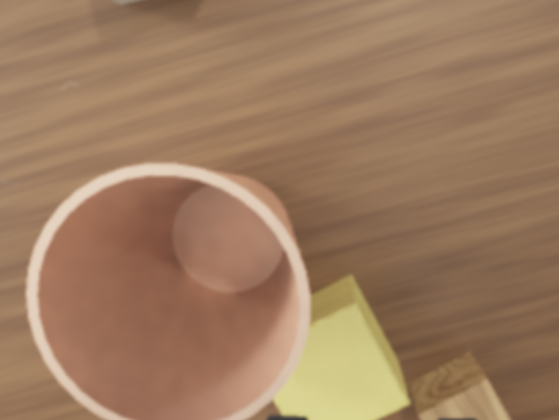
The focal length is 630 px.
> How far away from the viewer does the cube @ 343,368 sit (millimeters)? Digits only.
249
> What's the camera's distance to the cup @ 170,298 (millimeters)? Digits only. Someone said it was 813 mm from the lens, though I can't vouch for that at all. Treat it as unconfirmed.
267
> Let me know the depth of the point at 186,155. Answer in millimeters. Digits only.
292
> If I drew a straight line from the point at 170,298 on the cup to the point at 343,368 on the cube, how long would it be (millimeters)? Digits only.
78
